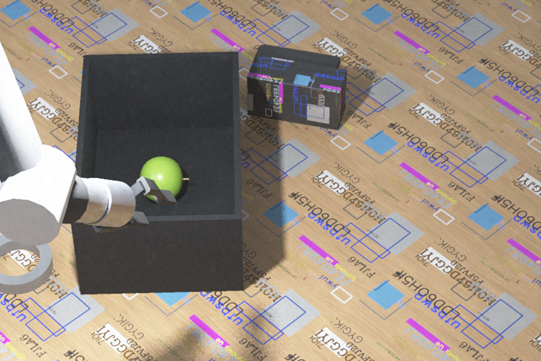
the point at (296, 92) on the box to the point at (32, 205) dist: 93 centimetres
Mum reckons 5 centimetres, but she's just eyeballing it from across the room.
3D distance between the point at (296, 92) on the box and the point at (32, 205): 93 centimetres
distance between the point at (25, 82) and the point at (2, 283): 49 centimetres
